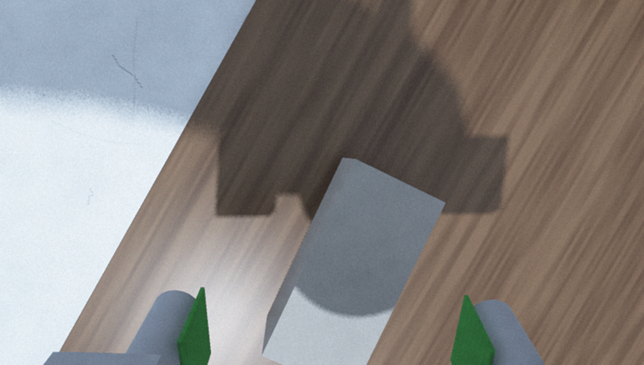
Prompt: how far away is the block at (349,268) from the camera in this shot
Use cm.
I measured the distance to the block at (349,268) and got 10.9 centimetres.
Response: 10.9 centimetres

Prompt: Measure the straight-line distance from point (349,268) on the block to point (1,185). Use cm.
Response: About 11.1 centimetres

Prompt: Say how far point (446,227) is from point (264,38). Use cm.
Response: About 8.6 centimetres

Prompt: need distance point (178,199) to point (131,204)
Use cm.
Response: About 1.5 centimetres

